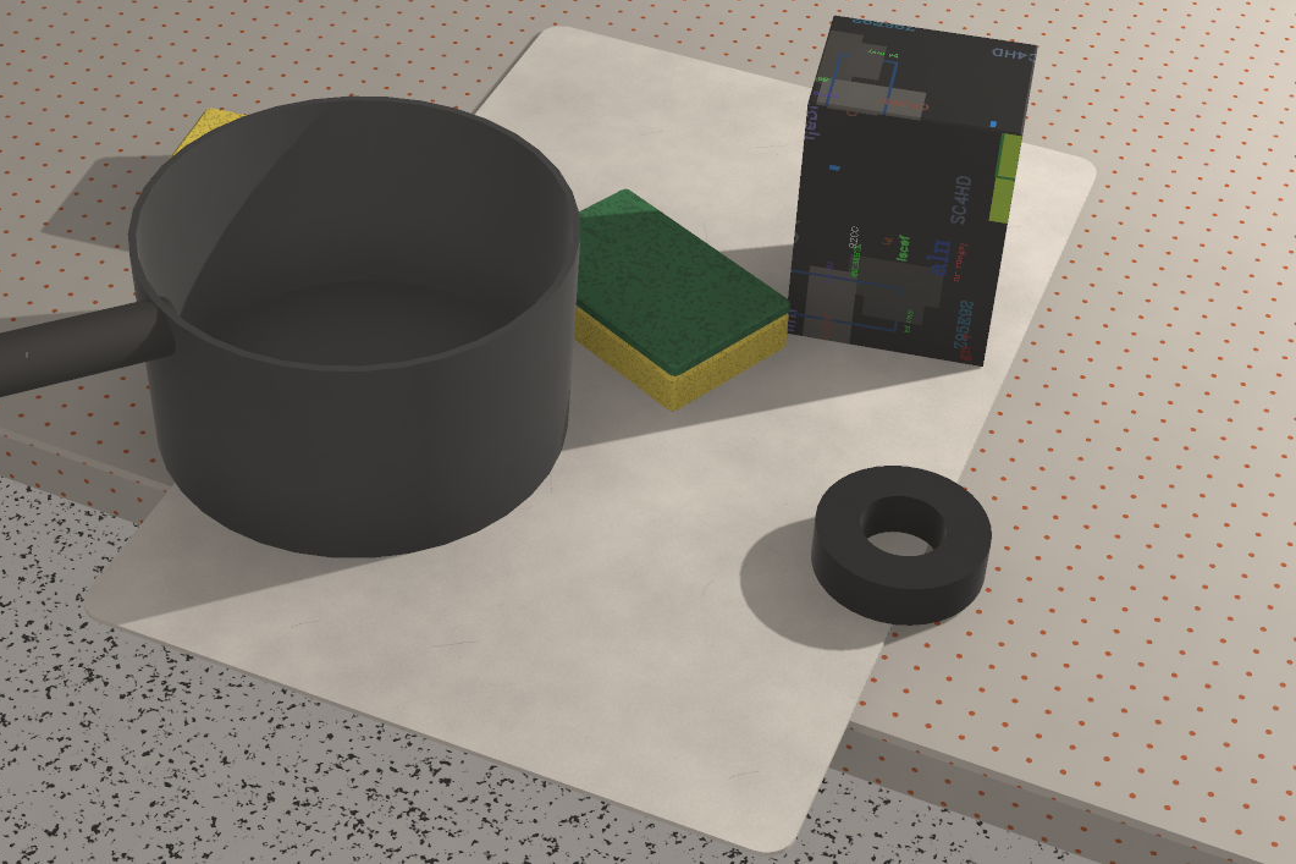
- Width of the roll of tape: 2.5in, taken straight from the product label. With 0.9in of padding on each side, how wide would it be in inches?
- 4.3in
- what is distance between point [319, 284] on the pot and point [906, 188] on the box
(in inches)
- about 9.8in
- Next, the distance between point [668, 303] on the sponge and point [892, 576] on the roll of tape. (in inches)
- about 6.5in
